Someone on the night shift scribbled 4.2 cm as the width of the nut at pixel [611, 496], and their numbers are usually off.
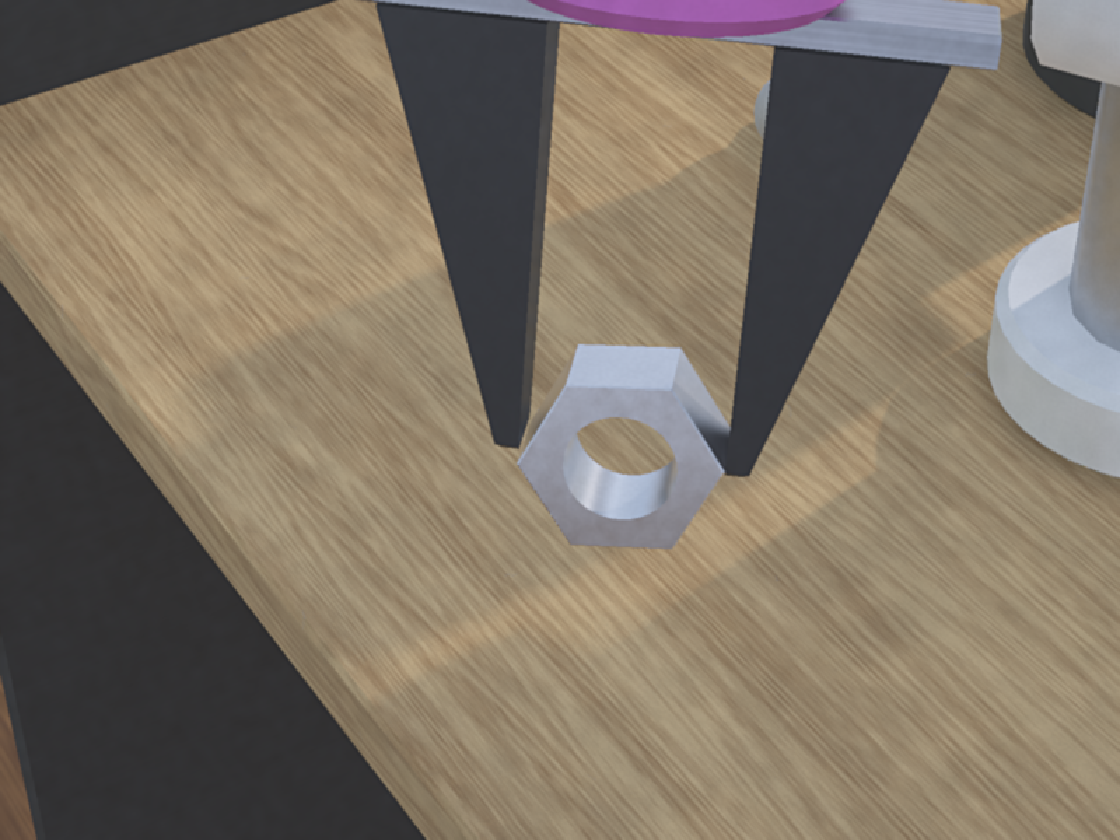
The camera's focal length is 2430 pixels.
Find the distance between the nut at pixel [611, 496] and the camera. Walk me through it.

Real span ≈ 3.6 cm
Edges: (523, 441), (726, 451)
Apparent span = √((726 - 523)² + (451 - 441)²) = 203 px
Depth = focal length × real span / apparent span = 2430 × 3.6 / 203 = 43.1 cm
